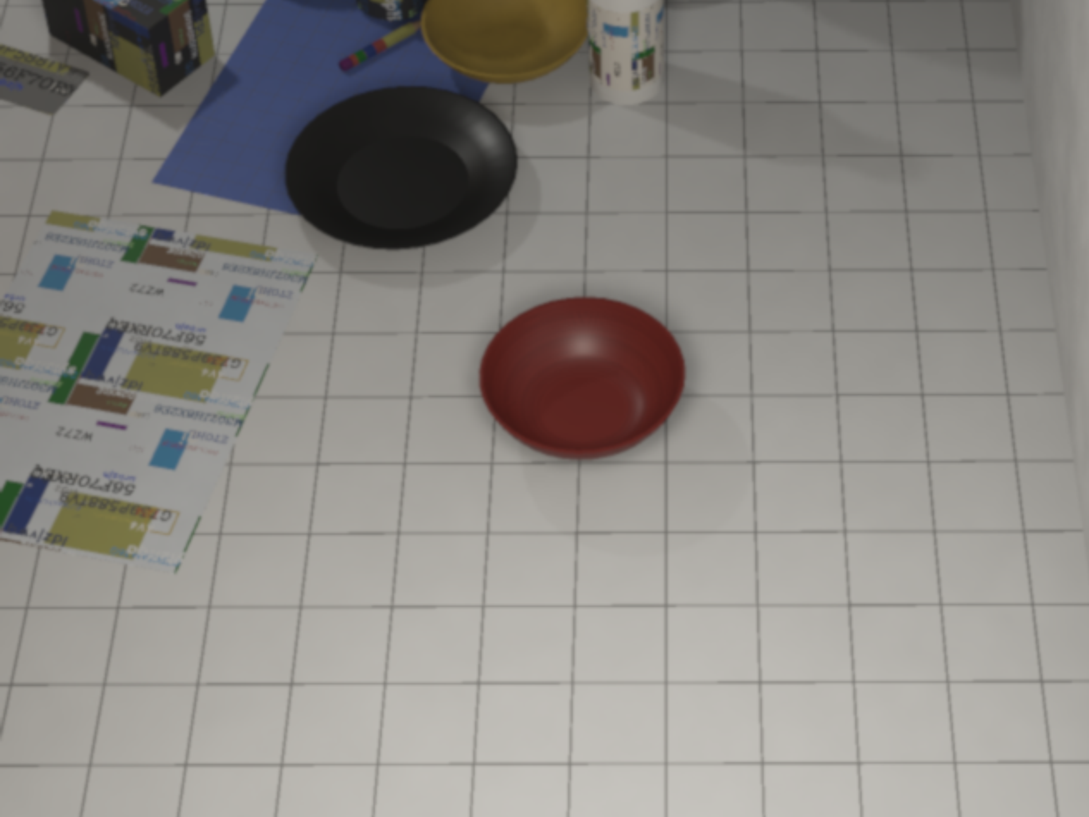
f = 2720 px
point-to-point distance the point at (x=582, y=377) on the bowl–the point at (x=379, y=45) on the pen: 38 cm
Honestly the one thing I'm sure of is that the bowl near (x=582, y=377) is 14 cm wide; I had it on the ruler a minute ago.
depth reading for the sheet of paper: 192 cm
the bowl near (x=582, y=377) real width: 14 cm
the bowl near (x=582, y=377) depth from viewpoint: 192 cm
